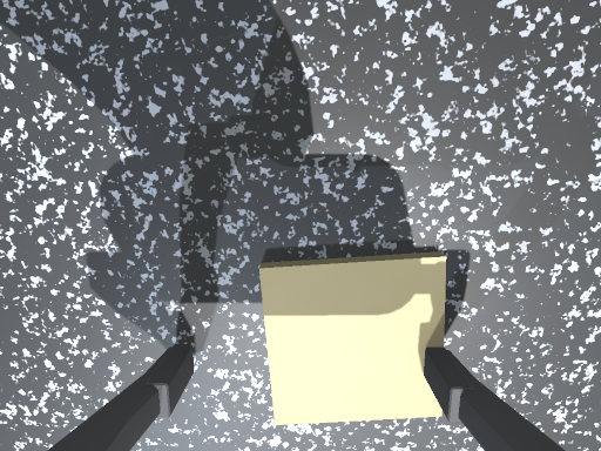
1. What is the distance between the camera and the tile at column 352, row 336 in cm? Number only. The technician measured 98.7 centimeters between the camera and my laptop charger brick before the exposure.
14
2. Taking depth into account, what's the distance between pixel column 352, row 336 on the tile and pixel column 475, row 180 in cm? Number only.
7.9
